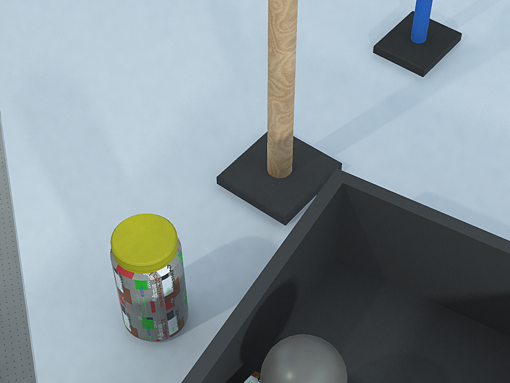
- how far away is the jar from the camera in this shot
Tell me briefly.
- Relative to the camera, the jar sits at a depth of 32.3 inches.
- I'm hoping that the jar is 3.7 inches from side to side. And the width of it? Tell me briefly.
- The true width of the jar is 2.5 inches.
